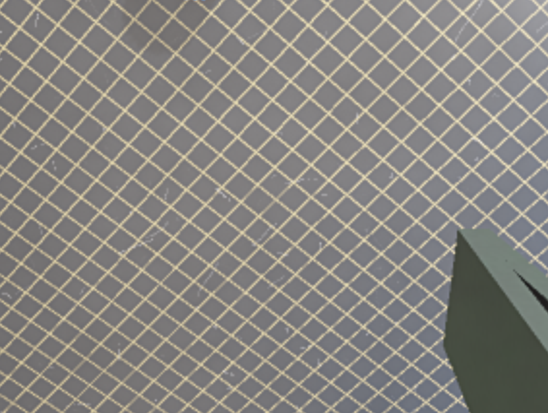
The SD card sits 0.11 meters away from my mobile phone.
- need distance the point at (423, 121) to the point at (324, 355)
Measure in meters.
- 0.14 meters
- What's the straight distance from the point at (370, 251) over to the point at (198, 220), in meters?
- 0.09 meters
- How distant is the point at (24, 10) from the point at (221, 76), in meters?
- 0.1 meters
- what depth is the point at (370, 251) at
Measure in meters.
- 0.43 meters
